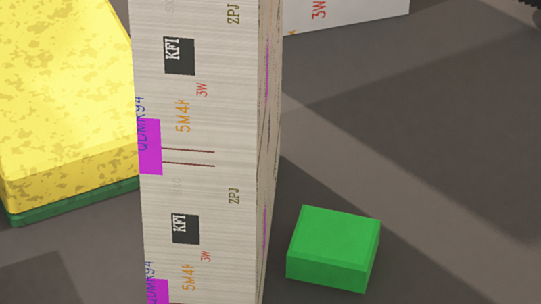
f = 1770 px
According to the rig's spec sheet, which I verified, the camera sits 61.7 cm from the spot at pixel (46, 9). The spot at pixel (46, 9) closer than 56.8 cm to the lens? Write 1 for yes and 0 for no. 0
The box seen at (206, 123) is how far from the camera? 46.9 cm
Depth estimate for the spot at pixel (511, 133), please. 61.6 cm
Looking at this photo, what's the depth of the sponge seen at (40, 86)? 59.2 cm
